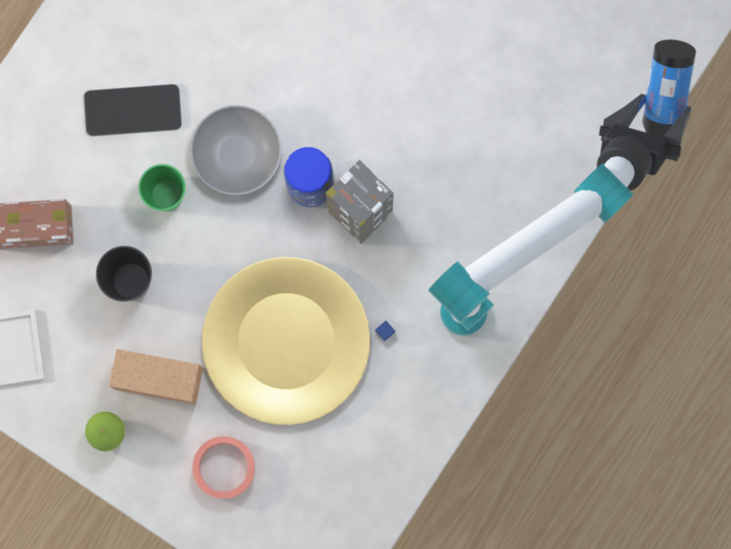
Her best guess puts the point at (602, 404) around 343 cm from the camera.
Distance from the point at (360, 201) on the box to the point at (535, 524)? 124 cm
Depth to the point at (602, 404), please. 446 cm
